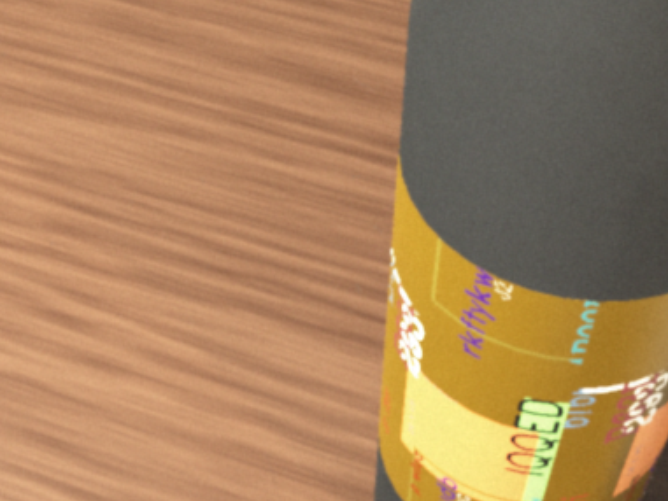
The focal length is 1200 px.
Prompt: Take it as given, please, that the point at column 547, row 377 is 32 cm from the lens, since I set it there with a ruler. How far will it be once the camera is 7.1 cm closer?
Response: 24.9 cm.

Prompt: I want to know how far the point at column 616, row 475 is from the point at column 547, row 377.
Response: Approximately 6.6 cm.

